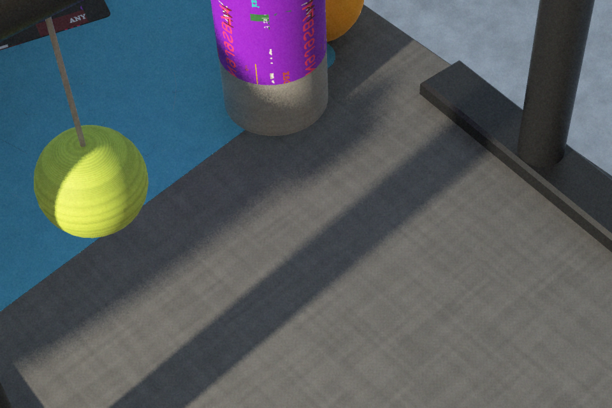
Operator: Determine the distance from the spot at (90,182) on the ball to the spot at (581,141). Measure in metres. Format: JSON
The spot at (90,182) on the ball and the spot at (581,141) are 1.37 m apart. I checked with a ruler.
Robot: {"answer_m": 1.37}
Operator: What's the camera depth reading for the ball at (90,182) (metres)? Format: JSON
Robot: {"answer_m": 0.34}
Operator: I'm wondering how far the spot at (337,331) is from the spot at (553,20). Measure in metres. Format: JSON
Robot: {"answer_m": 0.16}
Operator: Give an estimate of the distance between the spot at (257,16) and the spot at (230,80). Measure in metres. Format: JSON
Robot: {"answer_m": 0.05}
